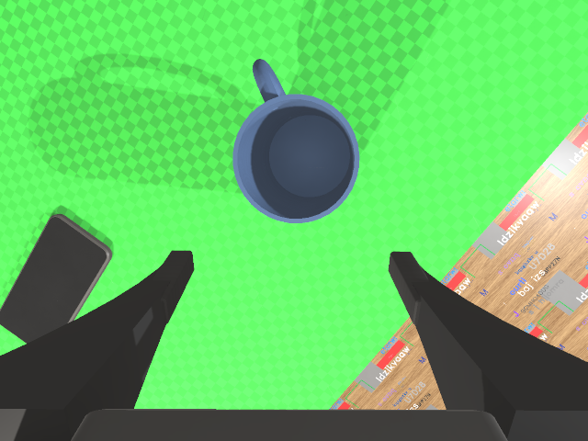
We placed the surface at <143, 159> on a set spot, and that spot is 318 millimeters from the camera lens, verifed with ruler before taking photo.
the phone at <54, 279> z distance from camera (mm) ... 342
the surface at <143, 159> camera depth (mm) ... 318
